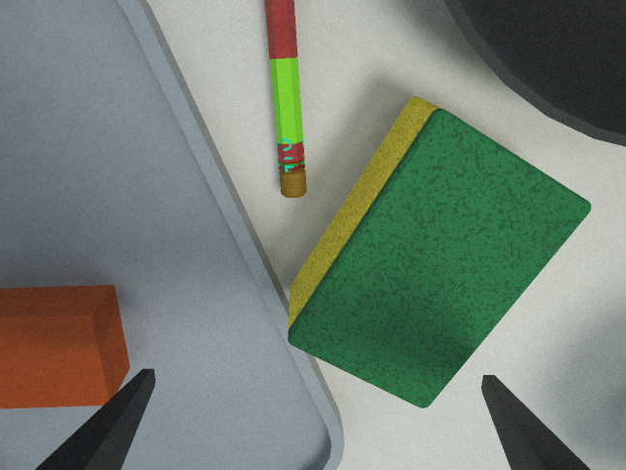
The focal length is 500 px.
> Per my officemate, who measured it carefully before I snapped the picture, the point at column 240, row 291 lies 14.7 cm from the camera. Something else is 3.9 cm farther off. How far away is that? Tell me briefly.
Going by the figure you gave, it's 18.6 cm.
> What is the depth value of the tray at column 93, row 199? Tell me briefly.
It's 13.6 cm away.
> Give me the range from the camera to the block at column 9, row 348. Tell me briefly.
Depth: 13.2 cm.
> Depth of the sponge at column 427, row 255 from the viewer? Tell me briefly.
It's 11.4 cm away.
